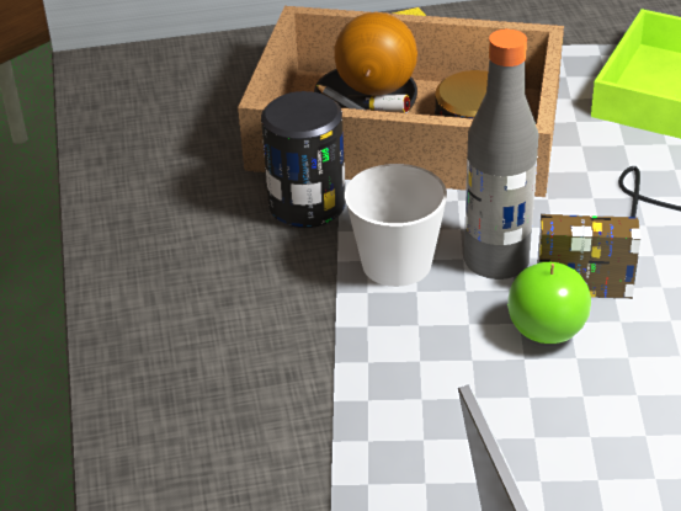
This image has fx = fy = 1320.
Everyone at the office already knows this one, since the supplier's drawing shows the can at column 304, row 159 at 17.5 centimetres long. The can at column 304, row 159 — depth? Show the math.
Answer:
True span = 17.5 cm (your figure)
Endpoints: (299, 91), (308, 226)
Apparent span = sqrt((308 - 299)^2 + (226 - 91)^2) = 135 px
Distance = focal length * true span / apparent span = 1320 * 17.5 / 135 = 171.1 cm
